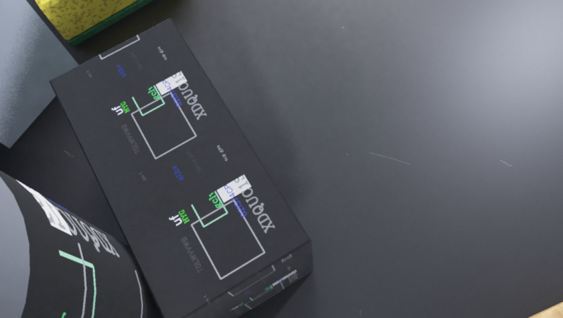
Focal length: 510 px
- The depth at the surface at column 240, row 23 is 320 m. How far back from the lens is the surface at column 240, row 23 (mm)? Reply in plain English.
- 320 m can't be right. It looks like about 316 millimeters.
